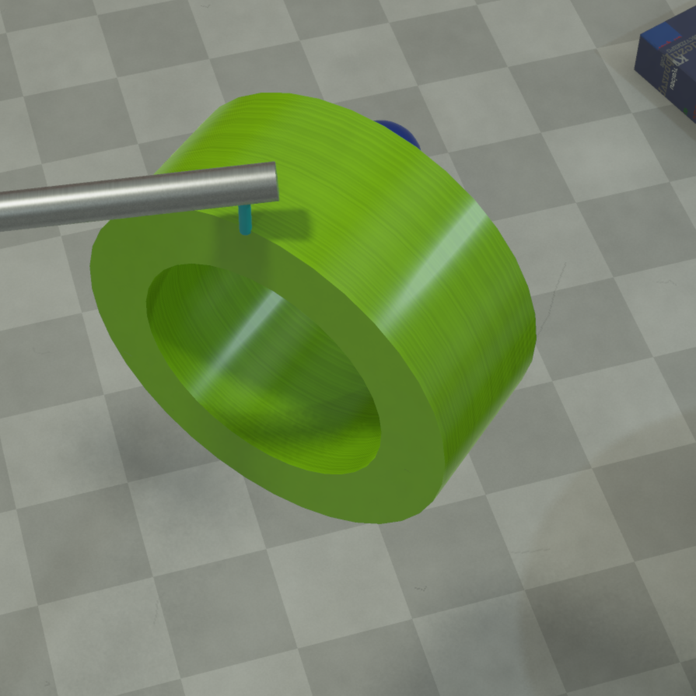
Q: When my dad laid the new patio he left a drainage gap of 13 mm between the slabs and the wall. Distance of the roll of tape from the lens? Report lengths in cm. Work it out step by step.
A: Real size ~ 11.0 cm
Edges: (167, 159), (470, 449)
Size in pixels = sqrt((470 - 167)**2 + (449 - 159)**2) = 419 px
Focal length ~ 1900 px
Depth = focal length * real size / size in pixels = 1900 * 11.0 / 419 = 49.9 cm
